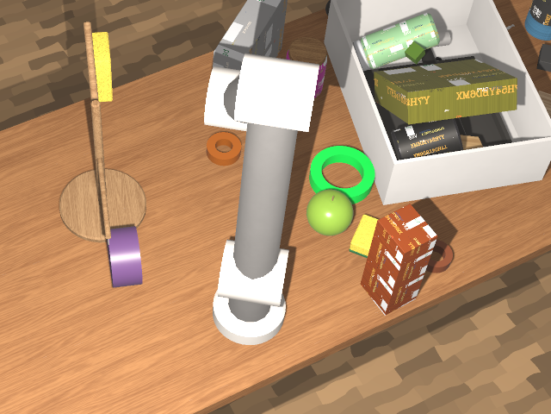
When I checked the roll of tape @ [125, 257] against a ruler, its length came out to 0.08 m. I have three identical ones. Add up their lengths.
0.24 m.

